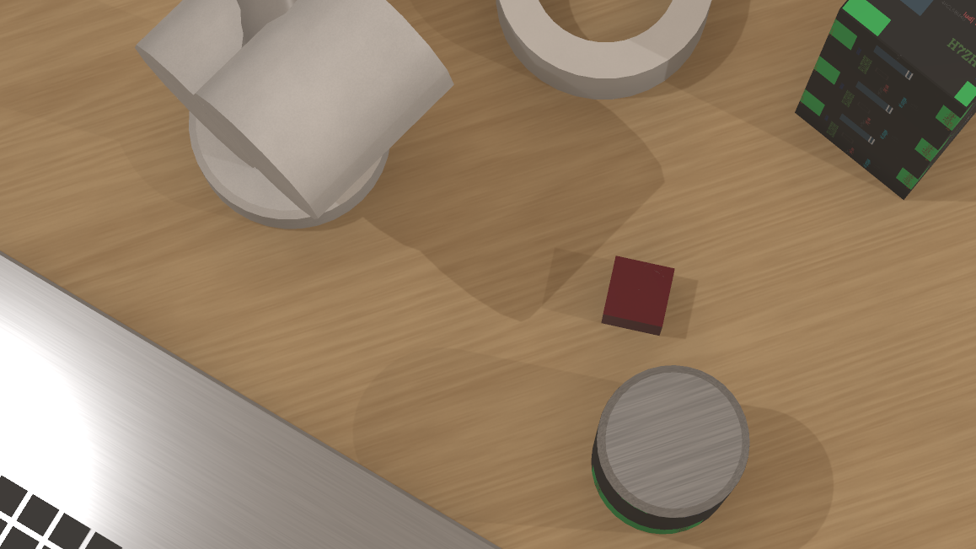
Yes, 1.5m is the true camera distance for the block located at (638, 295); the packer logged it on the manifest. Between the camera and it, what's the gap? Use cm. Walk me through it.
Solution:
Depth ≈ 150.0 cm (from the question)
So the depth is 150.0 cm.
